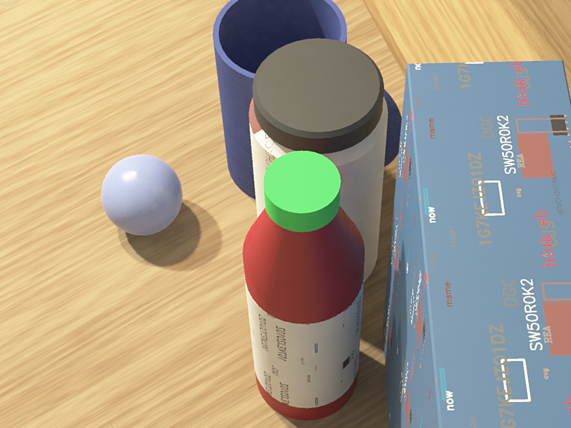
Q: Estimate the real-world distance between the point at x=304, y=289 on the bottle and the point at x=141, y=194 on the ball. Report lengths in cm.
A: Roughly 16.1 cm.
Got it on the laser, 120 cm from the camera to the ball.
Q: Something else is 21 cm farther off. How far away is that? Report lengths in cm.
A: 141 cm.
